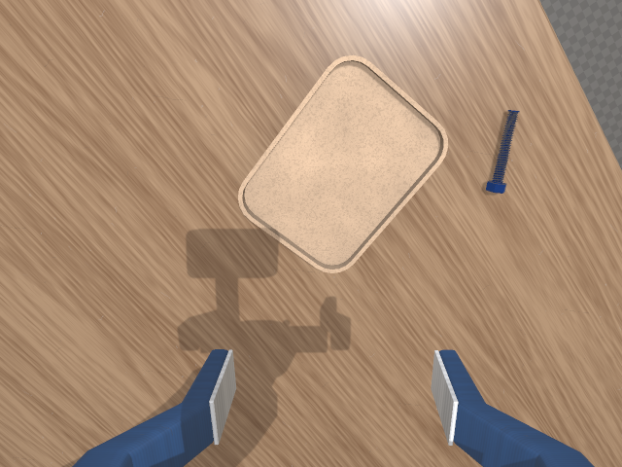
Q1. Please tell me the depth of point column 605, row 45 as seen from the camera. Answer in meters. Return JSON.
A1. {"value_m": 1.107}

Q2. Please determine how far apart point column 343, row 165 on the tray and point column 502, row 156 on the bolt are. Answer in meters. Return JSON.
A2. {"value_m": 0.111}

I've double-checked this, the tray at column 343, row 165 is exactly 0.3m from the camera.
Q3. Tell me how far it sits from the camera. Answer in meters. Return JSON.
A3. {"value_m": 0.3}

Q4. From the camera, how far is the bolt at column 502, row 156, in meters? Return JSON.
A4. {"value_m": 0.288}

